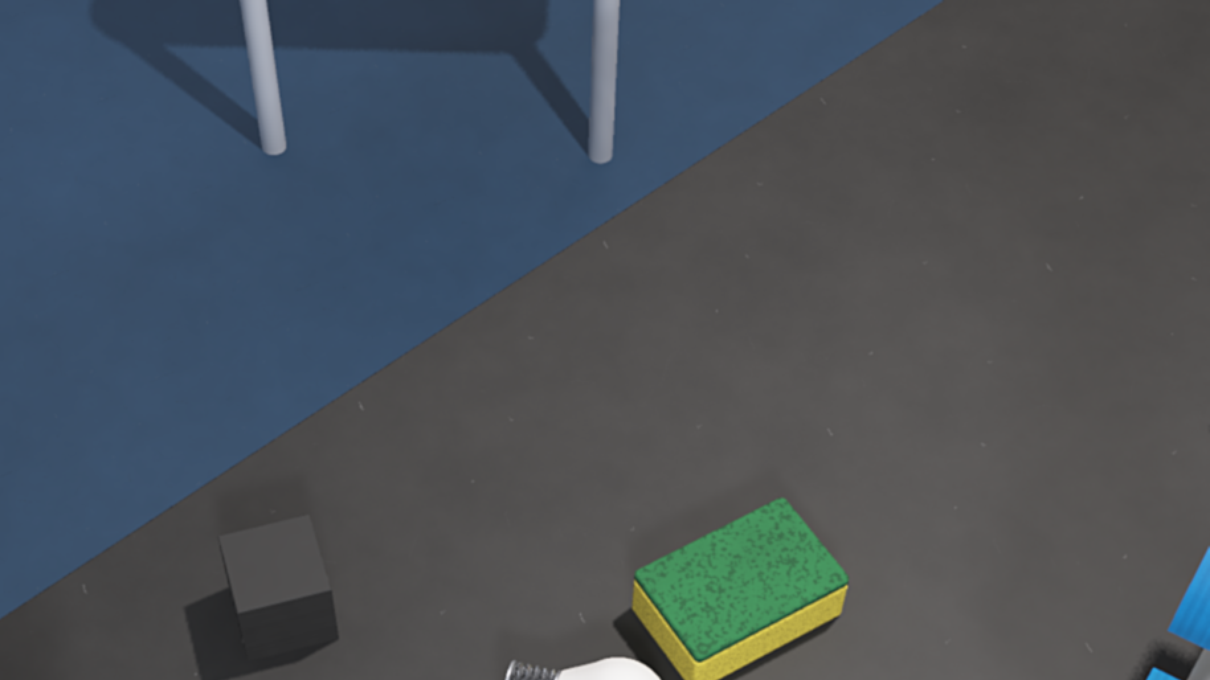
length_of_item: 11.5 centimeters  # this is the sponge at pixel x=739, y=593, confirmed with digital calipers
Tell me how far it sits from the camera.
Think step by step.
Actual size ~ 11.5 cm (given)
Edge pixels: (654, 637), (823, 547)
Size in pixels = sqrt((823 - 654)**2 + (637 - 547)**2) = 191 px
Focal length ~ 2010 px
Depth = focal length * actual size / size in pixels = 2010 * 11.5 / 191 = 121.0 cm
